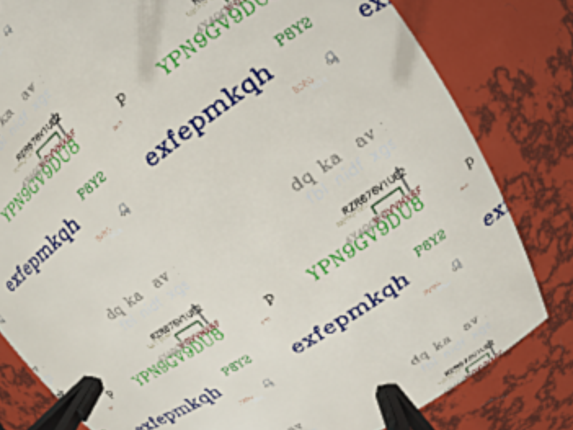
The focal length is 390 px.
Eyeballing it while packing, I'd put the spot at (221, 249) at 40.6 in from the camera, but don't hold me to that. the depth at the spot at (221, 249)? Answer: 5.2 in, roughly.
